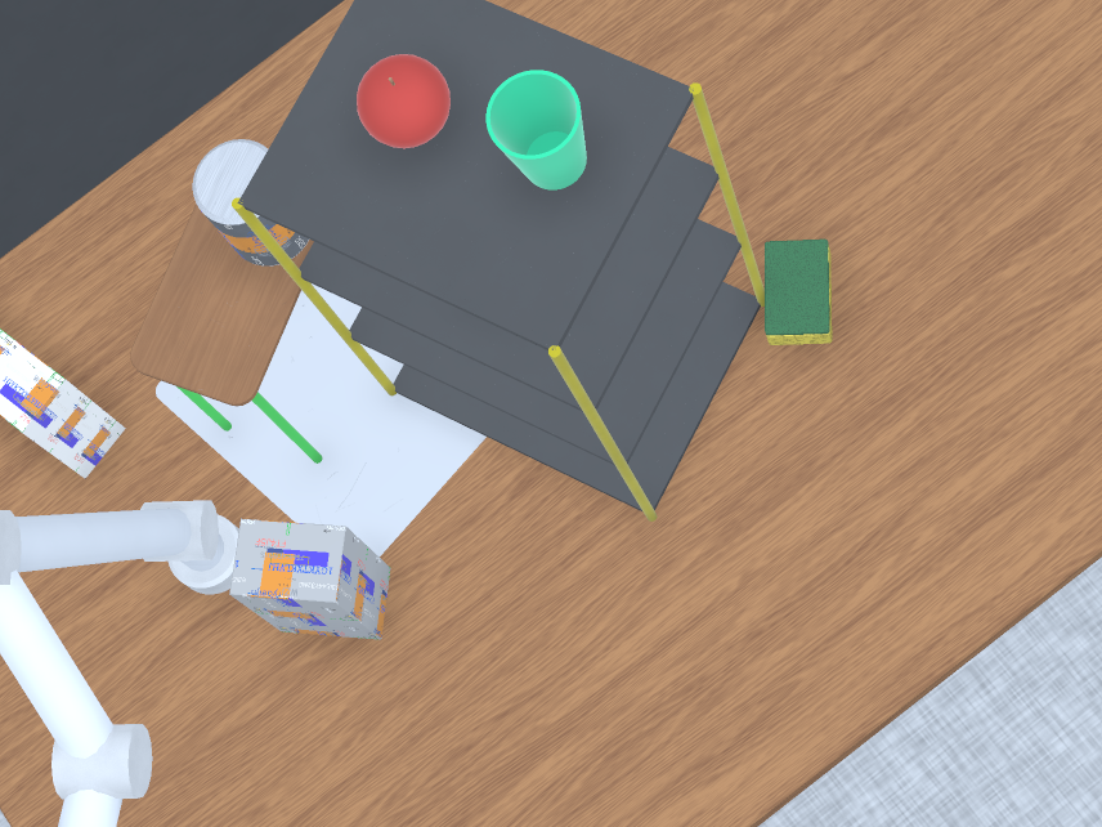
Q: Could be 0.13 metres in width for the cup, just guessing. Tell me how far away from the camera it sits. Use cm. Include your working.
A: Real size ~ 8.4 cm
Endpoints: (502, 82), (583, 167)
Apparent size = sqrt((583 - 502)**2 + (167 - 82)**2) = 117 px
Focal length ~ 2570 px
Distance from the camera = focal length * real size / apparent size = 2570 * 8.4 / 117 = 184.5 cm
